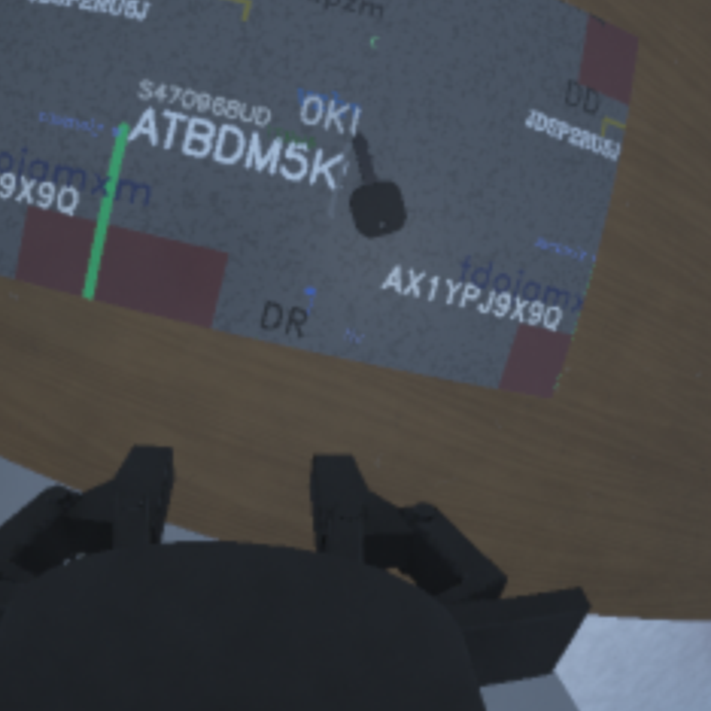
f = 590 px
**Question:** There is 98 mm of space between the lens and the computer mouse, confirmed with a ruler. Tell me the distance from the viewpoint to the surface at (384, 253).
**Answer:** Roughly 303 mm.

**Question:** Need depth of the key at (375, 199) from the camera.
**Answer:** Roughly 290 mm.

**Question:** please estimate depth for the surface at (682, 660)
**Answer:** Roughly 1879 mm.

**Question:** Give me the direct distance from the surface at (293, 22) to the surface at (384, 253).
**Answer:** Roughly 129 mm.

